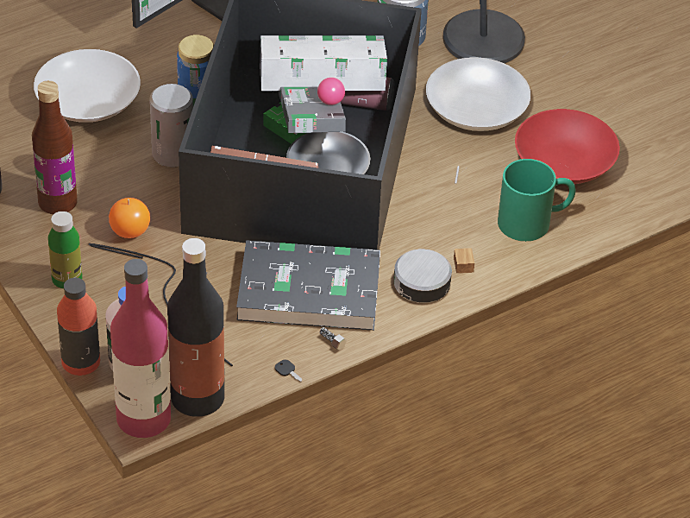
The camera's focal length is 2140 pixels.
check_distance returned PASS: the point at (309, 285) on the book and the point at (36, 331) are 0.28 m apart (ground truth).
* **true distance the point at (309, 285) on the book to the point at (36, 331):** 0.28 m.
